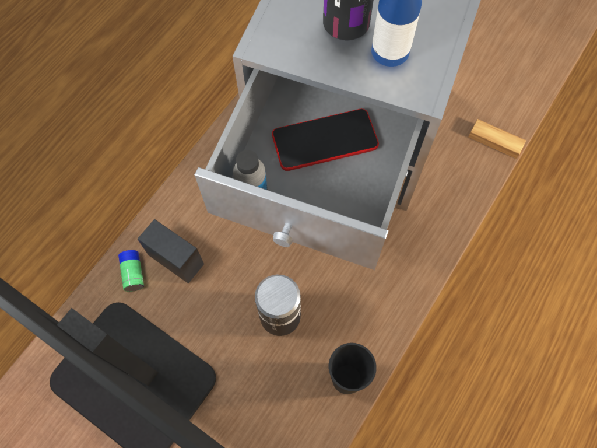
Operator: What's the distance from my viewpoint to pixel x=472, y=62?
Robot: Estimated at 118.2 centimetres.
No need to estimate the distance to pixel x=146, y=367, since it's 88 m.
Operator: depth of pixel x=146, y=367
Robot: That 88 m doesn't fit this picture. I'd estimate 88.4 centimetres.
